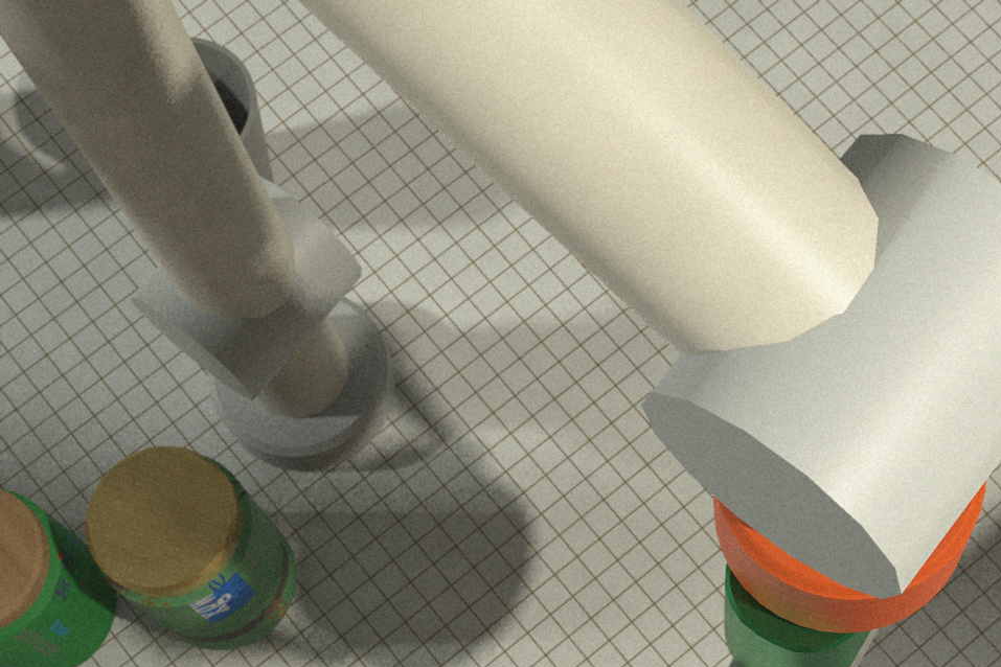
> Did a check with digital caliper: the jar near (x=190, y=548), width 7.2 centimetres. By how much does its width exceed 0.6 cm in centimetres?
It works out to 6.6 cm.
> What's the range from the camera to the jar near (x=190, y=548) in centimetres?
The camera is 86.4 cm from the jar near (x=190, y=548).
